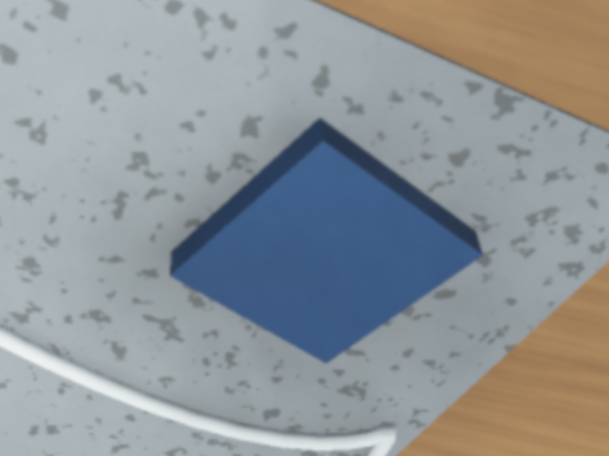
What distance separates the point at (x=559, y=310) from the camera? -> roughly 23.2 cm
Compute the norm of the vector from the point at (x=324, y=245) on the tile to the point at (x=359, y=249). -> roughly 0.8 cm
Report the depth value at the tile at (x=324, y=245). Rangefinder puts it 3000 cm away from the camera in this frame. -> Roughly 19.8 cm. The 3000 cm figure must have the wrong number or unit.
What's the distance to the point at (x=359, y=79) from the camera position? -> roughly 18 cm
